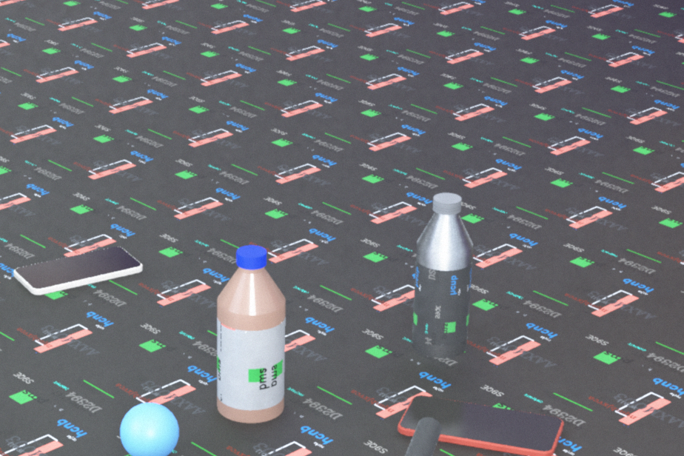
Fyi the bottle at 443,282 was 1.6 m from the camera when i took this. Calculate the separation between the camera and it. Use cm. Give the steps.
Distance ≈ 160.0 cm (your figure)
So the depth is 160.0 cm.
